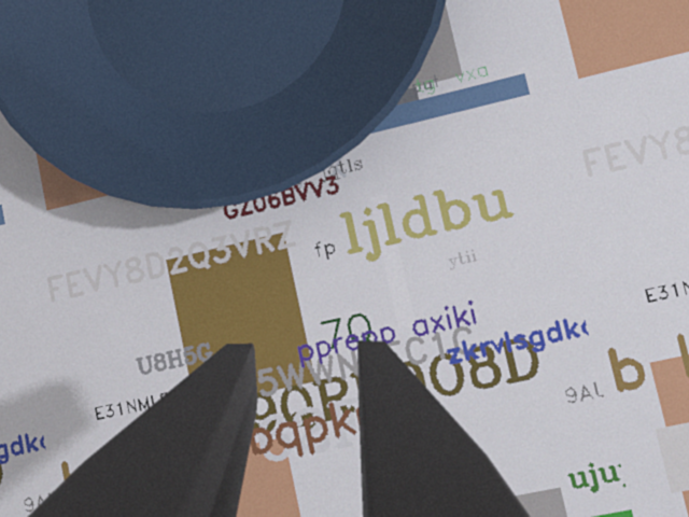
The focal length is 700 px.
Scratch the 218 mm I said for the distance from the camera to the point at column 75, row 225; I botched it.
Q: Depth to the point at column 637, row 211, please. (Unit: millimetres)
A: About 245 mm.
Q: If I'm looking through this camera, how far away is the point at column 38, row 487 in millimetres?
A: That's 268 mm.
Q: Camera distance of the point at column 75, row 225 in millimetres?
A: 272 mm, roughly.
